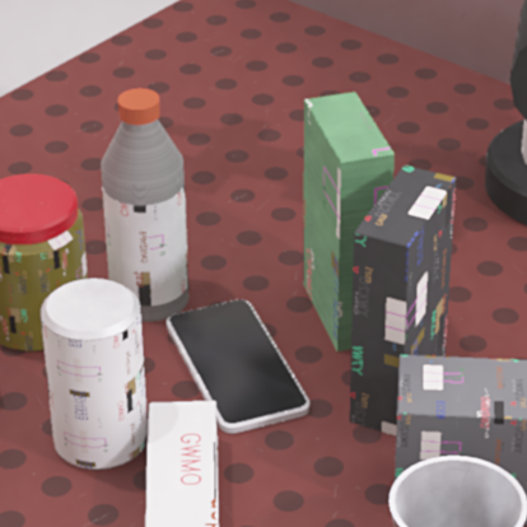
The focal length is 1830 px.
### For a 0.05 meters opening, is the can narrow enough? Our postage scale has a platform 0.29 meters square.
No

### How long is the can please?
Roughly 0.13 meters at its longest.

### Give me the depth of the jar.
The camera is 1.32 meters from the jar.

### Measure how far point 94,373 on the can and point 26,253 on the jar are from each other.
Around 0.14 meters.

